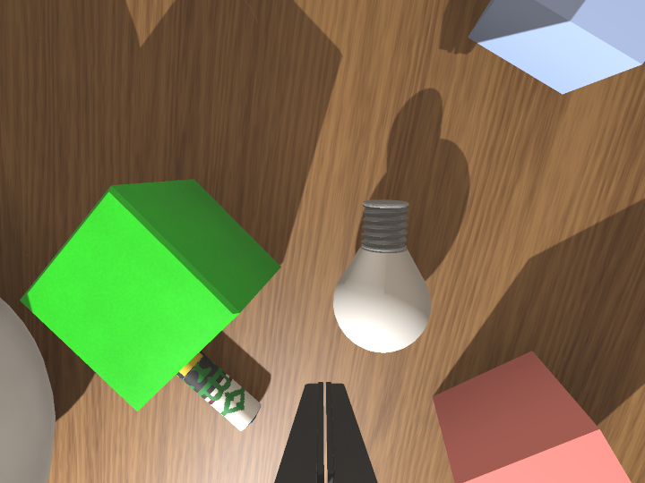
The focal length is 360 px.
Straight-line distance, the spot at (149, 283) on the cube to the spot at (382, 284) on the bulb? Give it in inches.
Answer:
My estimate is 2.9in.
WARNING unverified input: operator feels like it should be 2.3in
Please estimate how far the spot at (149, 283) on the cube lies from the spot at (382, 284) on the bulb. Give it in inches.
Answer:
It comes to 2.9in.
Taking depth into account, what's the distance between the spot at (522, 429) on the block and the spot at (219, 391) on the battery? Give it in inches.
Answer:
4.7in or so.
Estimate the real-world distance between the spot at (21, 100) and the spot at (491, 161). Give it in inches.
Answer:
About 8in apart.
